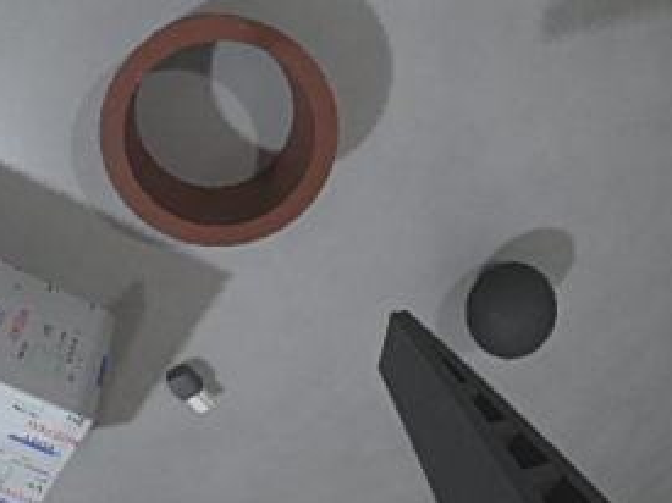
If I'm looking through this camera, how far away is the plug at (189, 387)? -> 291mm.
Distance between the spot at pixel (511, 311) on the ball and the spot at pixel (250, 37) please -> 193mm.
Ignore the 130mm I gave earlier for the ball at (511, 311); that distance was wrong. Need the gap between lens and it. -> 278mm.
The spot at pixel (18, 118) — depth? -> 211mm.
